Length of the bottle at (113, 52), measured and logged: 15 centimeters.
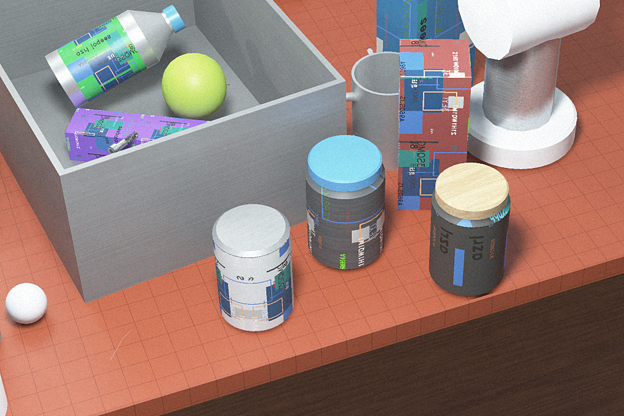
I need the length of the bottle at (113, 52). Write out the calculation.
Actual size ≈ 15.0 cm (from the question)
No estimate is needed, so the answer is 15.0 cm.
